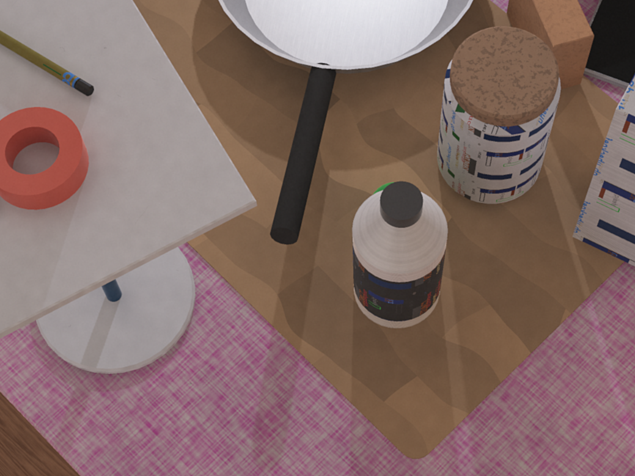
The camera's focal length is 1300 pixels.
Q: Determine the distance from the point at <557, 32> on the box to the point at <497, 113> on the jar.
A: The distance is about 5.7 in.
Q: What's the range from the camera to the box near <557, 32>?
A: Close to 41.3 in.
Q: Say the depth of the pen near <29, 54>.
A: Around 31.9 in.
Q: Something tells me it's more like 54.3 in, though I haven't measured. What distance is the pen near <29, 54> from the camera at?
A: About 31.9 in from the camera.
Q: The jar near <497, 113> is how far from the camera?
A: The depth is 37.2 in.
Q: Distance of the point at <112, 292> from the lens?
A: It's about 40.3 in away.
